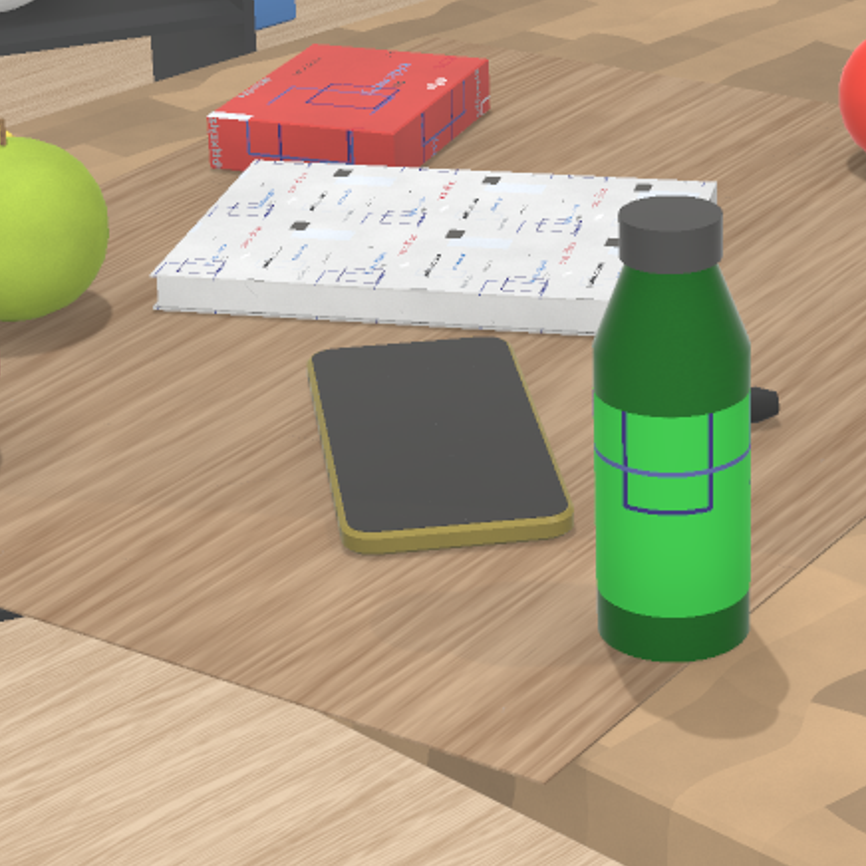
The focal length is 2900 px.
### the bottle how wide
4.5 cm.

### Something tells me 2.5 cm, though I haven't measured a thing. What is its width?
4.5 cm.

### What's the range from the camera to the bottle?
83.1 cm.

